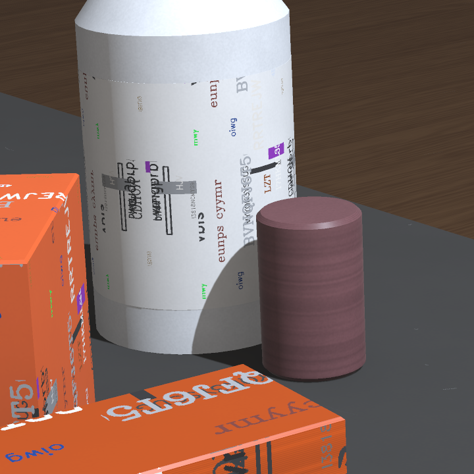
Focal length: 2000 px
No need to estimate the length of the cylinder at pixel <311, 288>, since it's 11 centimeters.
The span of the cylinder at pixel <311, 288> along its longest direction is 11 centimeters.
